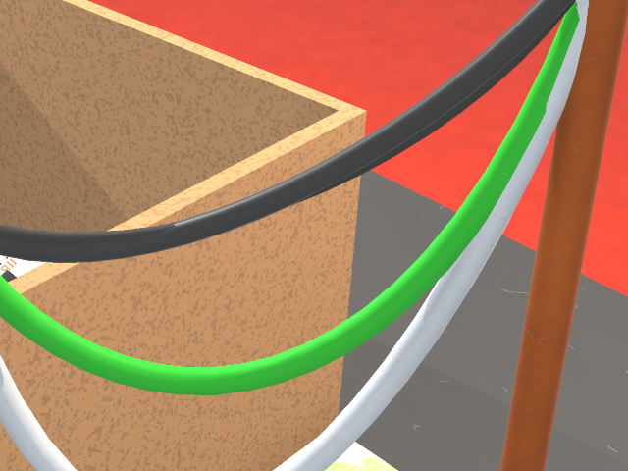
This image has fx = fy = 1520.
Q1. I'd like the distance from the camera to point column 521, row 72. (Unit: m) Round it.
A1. 3.39

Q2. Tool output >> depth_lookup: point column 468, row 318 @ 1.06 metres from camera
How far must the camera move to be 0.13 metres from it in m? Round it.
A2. 0.93

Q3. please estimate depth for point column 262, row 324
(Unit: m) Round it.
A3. 0.83

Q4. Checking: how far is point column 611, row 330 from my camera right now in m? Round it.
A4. 1.06

